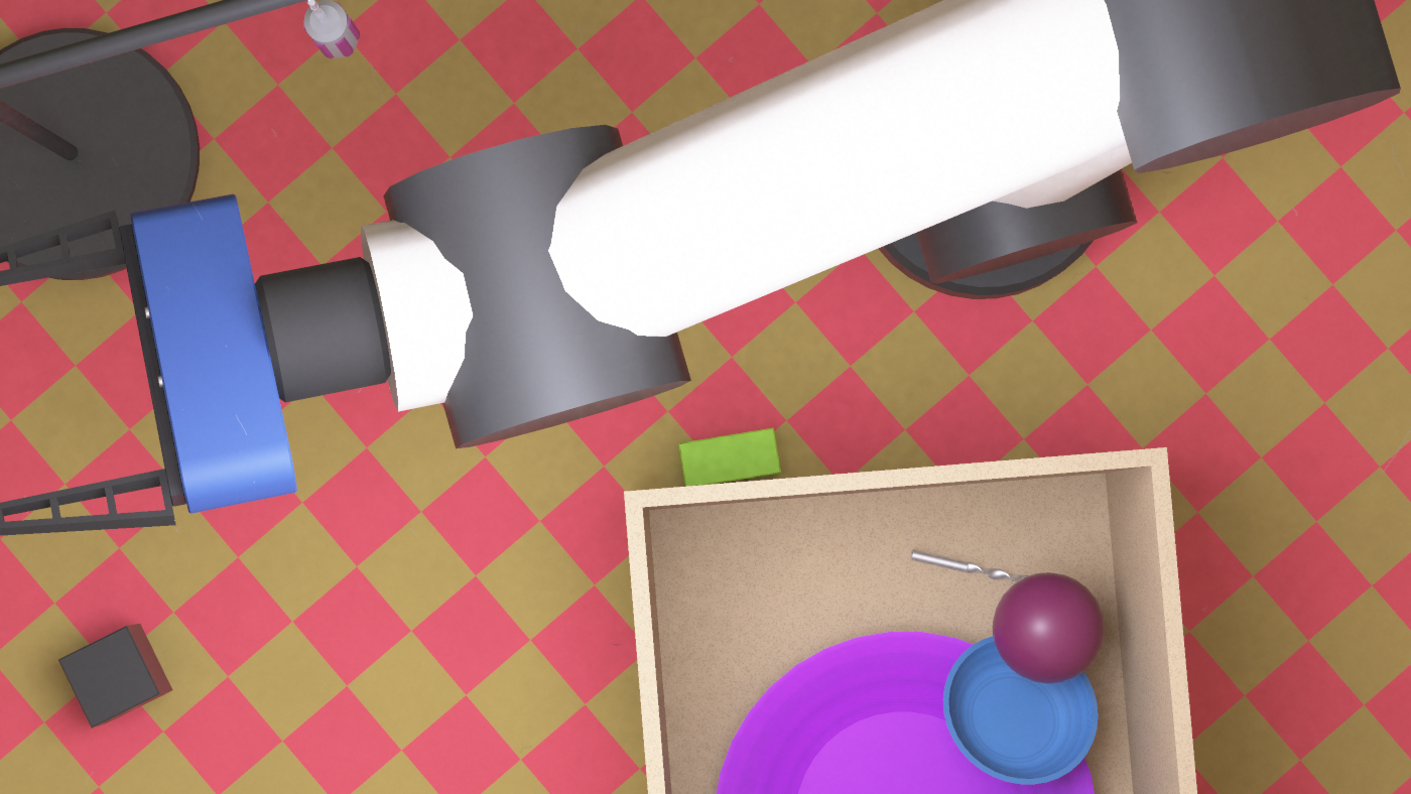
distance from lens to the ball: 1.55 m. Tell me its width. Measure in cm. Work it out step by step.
Distance from the camera ≈ 155.0 cm (as stated)
Edge pixels: (993, 628), (1104, 628)
Span in the image = 1104 - 993 = 111 px
Focal length ≈ 3030 px
True span = distance from the camera * span in the image / focal length = 155.0 * 111 / 3030 = 5.7 cm
